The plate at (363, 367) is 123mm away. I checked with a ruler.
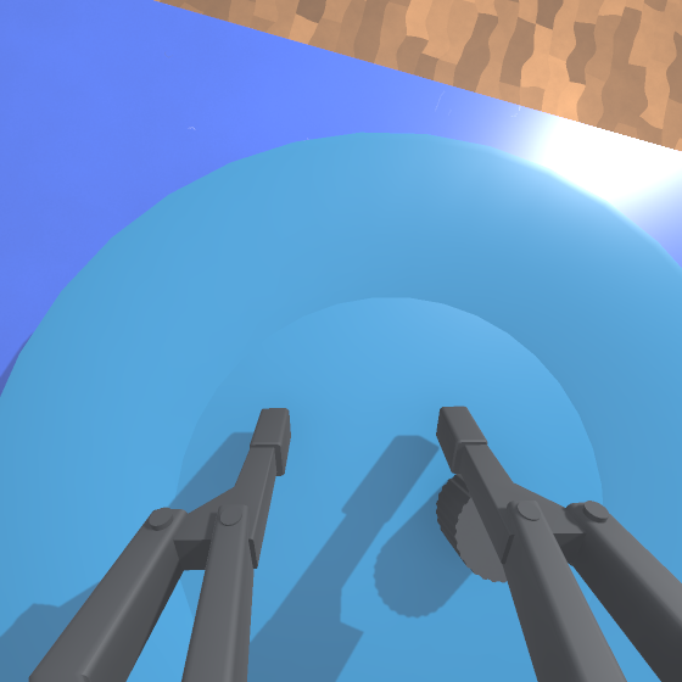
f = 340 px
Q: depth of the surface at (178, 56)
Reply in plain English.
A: It's 133mm away.
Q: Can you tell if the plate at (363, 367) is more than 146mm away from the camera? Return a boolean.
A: False
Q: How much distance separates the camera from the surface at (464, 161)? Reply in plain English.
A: It's 120mm away.
